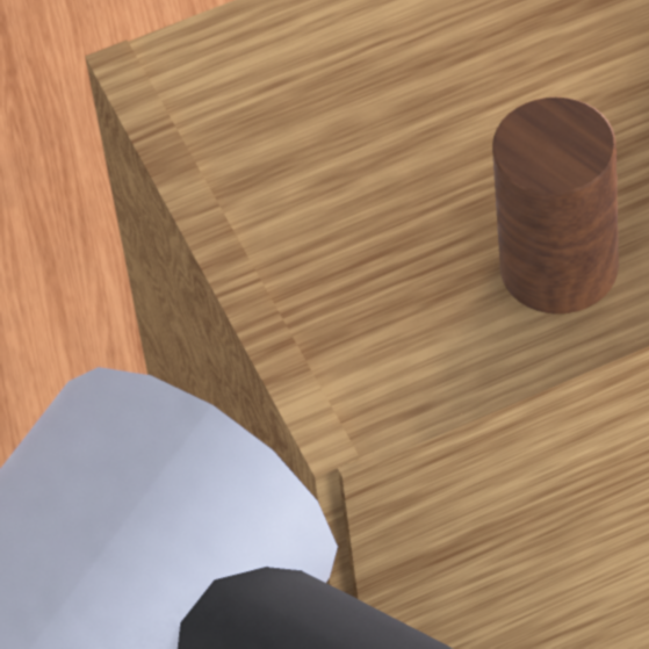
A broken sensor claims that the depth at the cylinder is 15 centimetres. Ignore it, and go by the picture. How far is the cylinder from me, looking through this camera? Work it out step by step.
Actual size ≈ 3.8 cm
Edges: (496, 207), (617, 203)
Size in the image = √((617 - 496)² + (207 - 203)²) = 121 px
Focal length ≈ 3910 px
Distance from the camera = focal length · actual size / size in the image = 3910 · 3.8 / 121 = 122.8 cm
